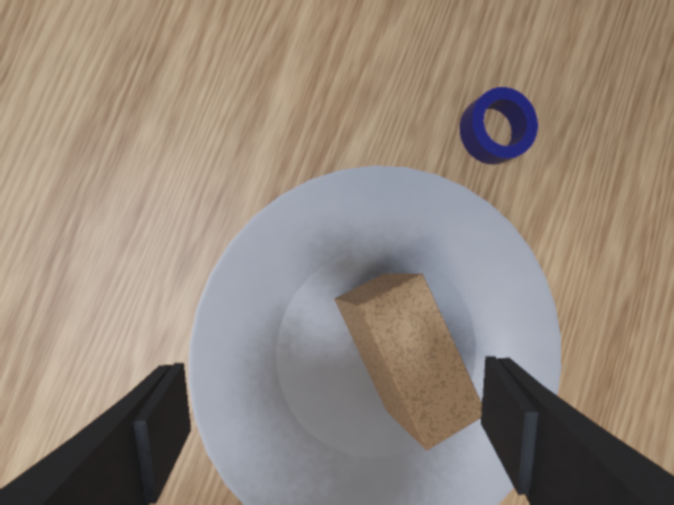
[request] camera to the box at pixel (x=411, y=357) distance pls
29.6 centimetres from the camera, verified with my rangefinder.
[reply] 29.6 centimetres.
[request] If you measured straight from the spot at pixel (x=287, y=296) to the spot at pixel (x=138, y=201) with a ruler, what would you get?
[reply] 13.9 centimetres.
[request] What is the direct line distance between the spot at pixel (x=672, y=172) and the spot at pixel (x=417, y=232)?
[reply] 28.4 centimetres.
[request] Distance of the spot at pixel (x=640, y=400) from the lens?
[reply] 43.7 centimetres.
